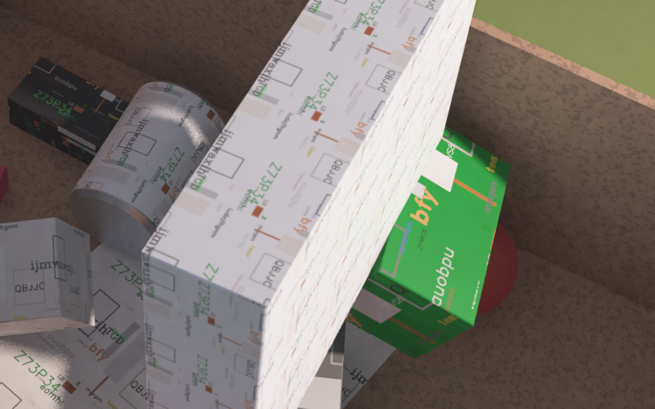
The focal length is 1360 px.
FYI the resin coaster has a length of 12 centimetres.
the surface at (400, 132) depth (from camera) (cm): 72.1
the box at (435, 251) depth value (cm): 84.7
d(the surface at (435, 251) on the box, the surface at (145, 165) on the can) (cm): 21.9
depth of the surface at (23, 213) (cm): 98.4
